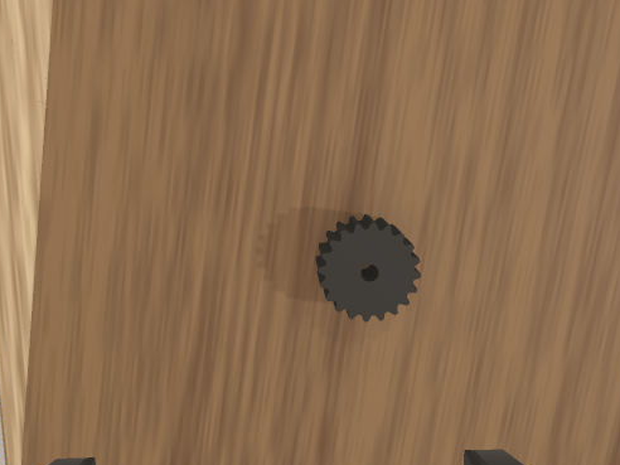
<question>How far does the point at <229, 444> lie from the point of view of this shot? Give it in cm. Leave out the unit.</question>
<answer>27.3</answer>
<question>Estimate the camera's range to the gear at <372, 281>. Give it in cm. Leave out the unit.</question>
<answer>24</answer>
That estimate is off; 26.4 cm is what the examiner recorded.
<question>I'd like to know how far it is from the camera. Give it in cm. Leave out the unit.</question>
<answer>26.4</answer>
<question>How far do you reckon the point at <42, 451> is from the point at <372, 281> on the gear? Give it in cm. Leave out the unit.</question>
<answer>18.7</answer>
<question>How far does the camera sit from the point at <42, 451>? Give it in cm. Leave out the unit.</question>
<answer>29.6</answer>
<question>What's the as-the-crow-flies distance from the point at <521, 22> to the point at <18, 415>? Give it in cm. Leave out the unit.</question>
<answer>30.3</answer>
